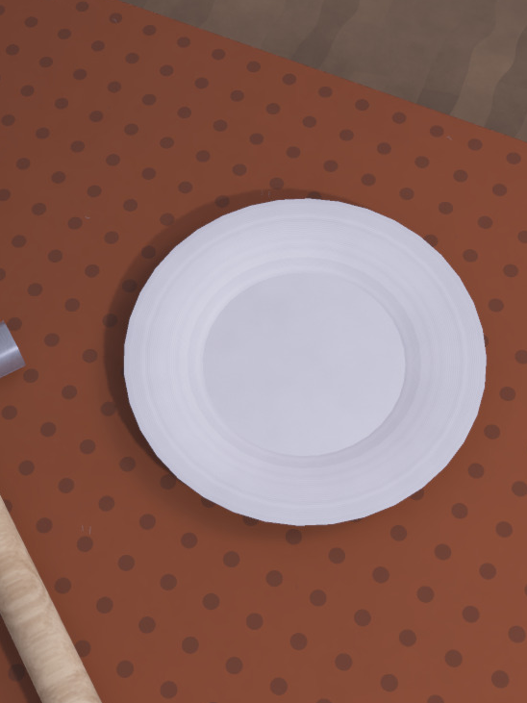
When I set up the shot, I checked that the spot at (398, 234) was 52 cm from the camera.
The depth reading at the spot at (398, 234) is 52 cm.
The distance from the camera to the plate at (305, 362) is 50.4 cm.
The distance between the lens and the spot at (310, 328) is 51.1 cm.
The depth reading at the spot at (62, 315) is 51.8 cm.
